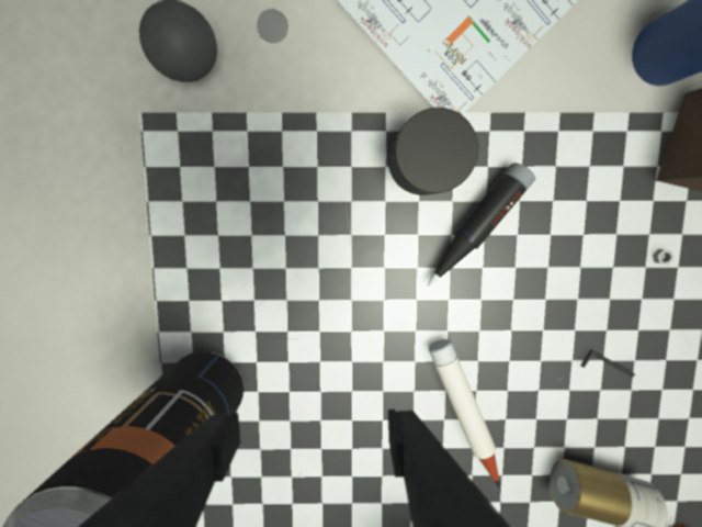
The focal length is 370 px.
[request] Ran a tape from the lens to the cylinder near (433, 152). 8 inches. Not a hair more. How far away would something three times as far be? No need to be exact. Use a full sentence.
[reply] That would be 24 inches.
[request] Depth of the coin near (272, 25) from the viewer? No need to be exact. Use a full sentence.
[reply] The distance from the camera to the coin near (272, 25) is 9 inches.
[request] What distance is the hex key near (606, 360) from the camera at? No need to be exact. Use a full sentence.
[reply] Along the camera's viewing axis, the hex key near (606, 360) is 10 inches out.
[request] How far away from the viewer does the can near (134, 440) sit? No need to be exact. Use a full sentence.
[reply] The distance between the lens and the can near (134, 440) is 6 inches.
